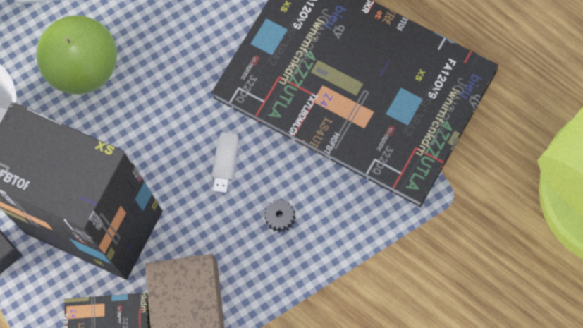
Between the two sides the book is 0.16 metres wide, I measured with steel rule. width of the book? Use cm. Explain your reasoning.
Actual span = 16.0 cm (your figure)
No estimate is needed, so the answer is 16.0 cm.
